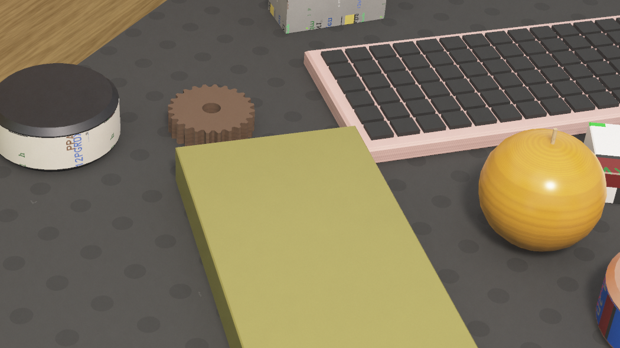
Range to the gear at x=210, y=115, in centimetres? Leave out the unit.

78.3

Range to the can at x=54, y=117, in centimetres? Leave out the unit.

73.9

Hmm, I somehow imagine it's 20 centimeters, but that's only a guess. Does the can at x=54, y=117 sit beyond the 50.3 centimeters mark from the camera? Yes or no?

yes

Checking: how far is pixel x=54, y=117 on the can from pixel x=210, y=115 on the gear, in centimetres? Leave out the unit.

10.6

